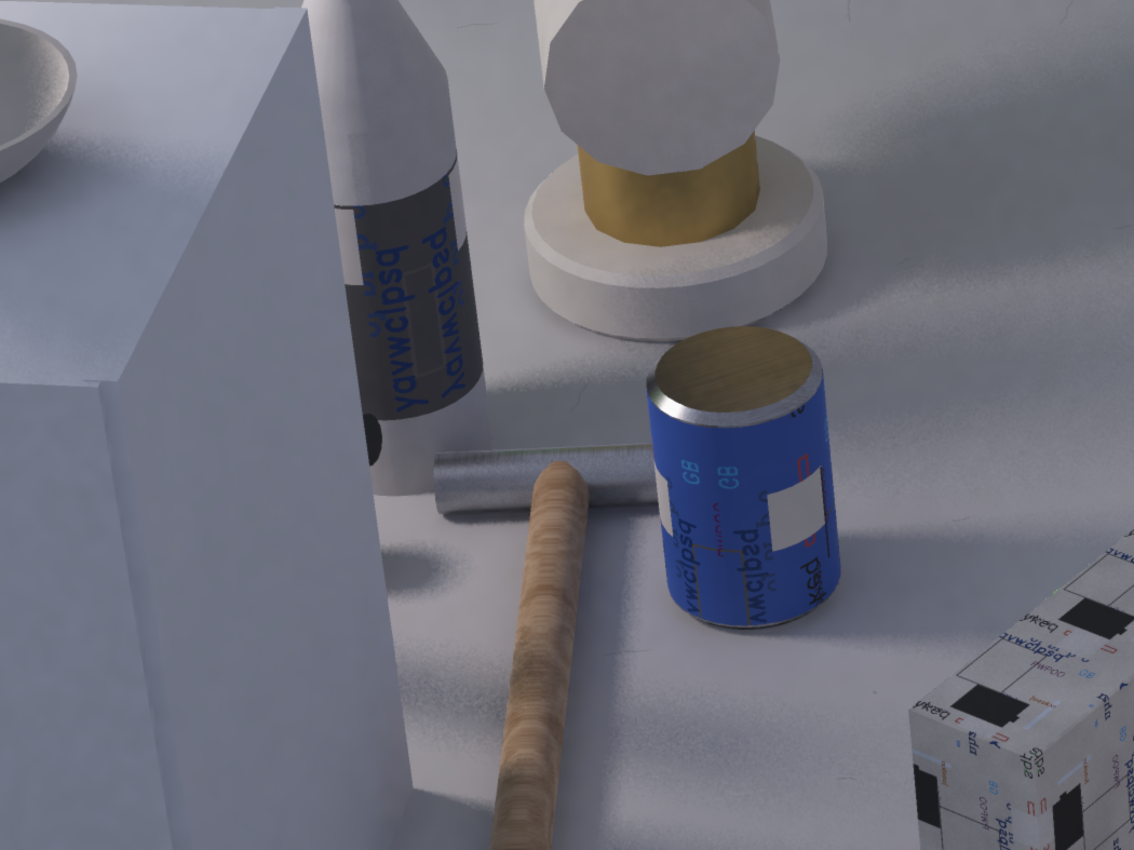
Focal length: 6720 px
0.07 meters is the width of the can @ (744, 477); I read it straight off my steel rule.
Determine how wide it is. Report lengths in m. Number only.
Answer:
0.07
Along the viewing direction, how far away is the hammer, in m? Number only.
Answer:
2.7
